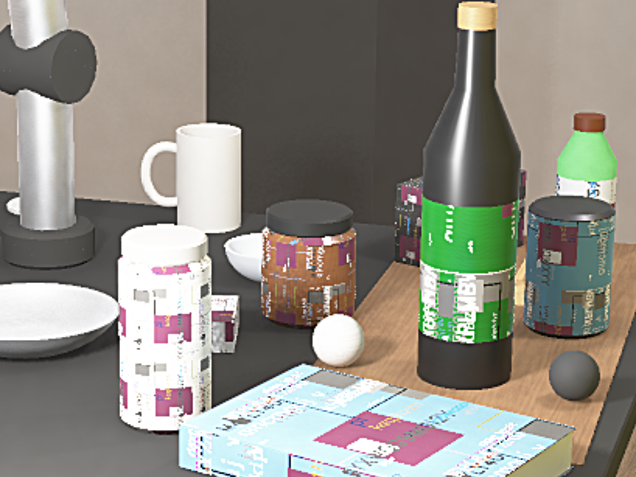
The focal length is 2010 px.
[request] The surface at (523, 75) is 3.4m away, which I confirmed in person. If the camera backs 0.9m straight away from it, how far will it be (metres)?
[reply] 4.3m
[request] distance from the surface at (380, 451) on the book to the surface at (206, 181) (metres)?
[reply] 0.51m
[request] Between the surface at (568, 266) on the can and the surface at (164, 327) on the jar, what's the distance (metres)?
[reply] 0.3m
